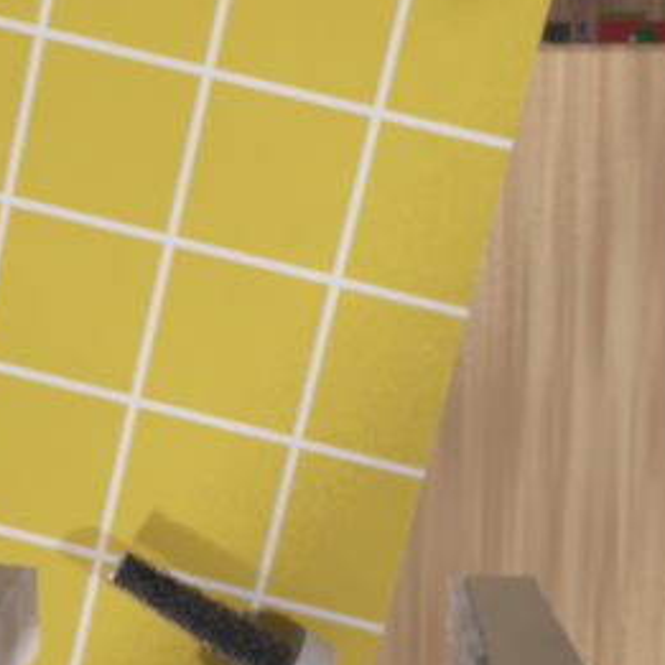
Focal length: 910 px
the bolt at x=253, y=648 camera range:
25 centimeters
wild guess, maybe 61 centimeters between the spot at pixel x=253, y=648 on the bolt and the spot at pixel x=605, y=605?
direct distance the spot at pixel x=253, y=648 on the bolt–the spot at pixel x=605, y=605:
10 centimeters
